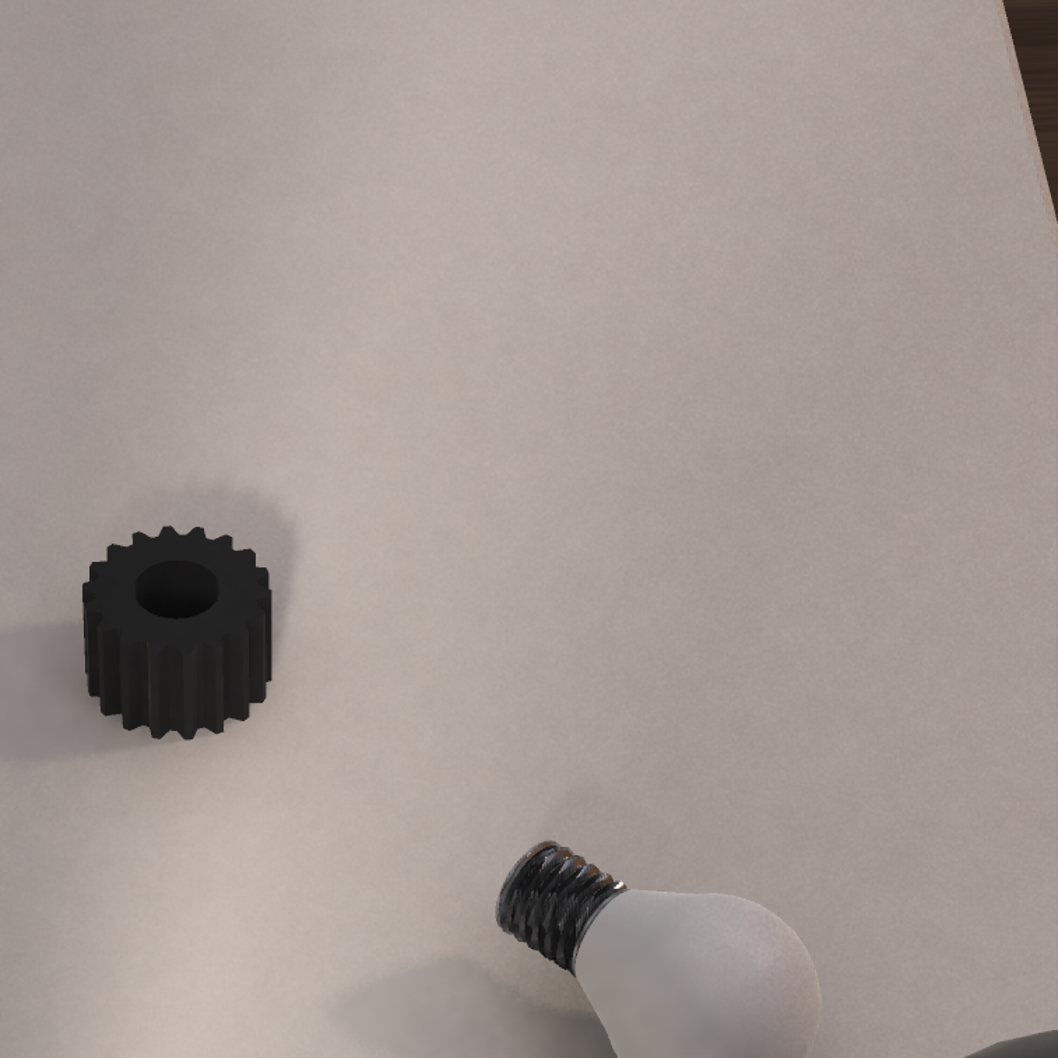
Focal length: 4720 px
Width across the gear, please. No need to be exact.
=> 3 cm.
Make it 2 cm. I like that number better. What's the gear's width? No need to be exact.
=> 3 cm.
